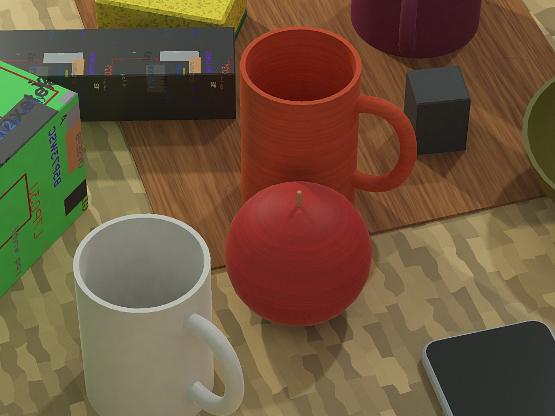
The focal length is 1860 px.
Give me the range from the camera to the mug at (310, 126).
roughly 104.4 cm

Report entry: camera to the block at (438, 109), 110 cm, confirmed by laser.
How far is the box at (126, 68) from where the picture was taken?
roughly 112.3 cm

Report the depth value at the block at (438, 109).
110 cm

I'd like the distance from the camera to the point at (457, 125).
roughly 111.2 cm

